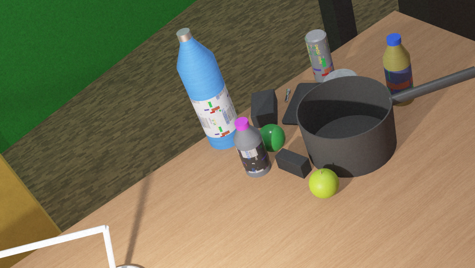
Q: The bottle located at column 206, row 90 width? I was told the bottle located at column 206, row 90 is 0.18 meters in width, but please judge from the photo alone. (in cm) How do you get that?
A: Distance ≈ 128.0 cm
Edges: (188, 95), (223, 81)
Apparent span = √((223 − 188)² + (95 − 81)²) = 38 px
Focal length ≈ 570 px
Real span = distance × apparent span / focal length = 128.0 × 38 / 570 = 8.5 cm
